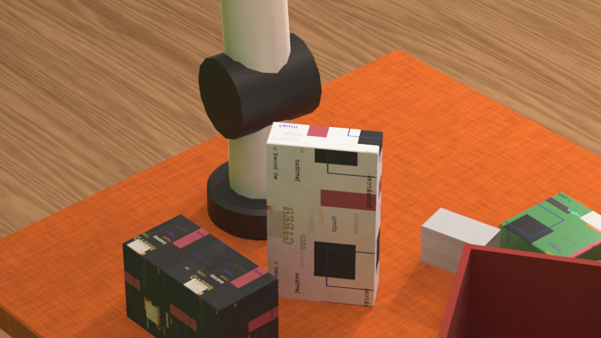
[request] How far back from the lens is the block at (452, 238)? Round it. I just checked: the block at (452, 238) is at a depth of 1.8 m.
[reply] 1.8 m.
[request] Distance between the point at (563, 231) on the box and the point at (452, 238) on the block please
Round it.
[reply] 0.1 m.
